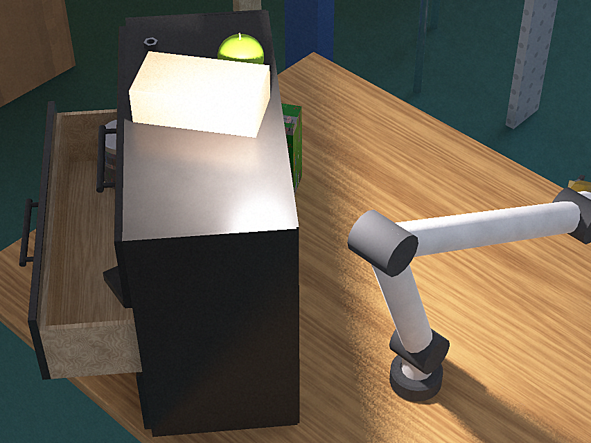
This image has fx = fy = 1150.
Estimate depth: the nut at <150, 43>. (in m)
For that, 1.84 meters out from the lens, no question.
1.84

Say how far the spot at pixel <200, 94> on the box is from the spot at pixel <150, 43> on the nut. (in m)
0.22

